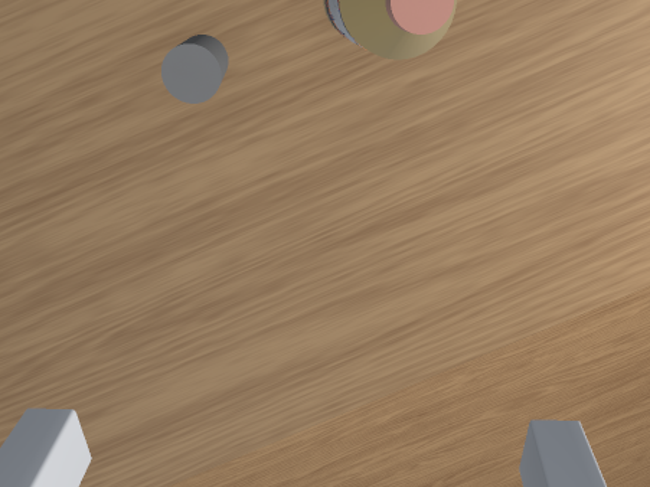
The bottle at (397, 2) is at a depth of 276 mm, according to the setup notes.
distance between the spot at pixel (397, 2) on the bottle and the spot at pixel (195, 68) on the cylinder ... 132 mm
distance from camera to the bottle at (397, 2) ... 276 mm
